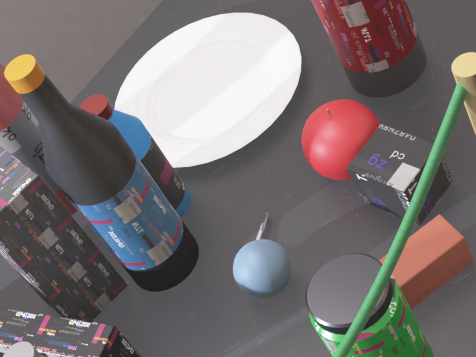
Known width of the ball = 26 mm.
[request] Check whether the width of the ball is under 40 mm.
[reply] Yes.
